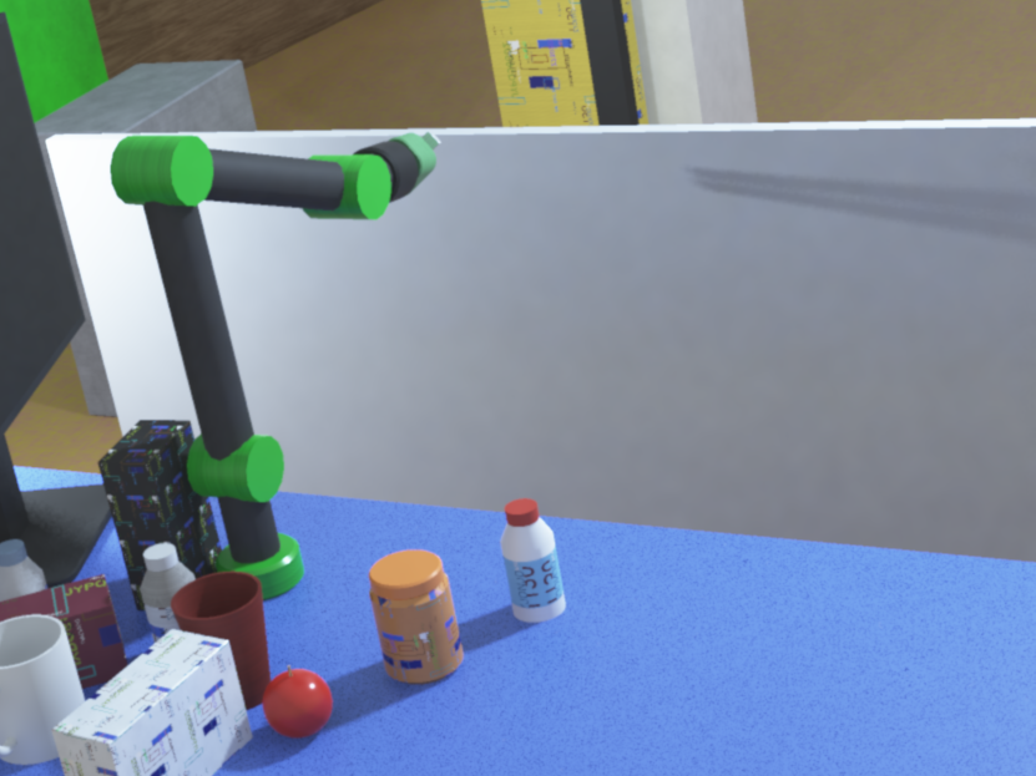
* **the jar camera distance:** 1.9 metres
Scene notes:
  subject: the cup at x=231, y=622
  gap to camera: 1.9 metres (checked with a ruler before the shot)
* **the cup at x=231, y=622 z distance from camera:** 1.9 metres
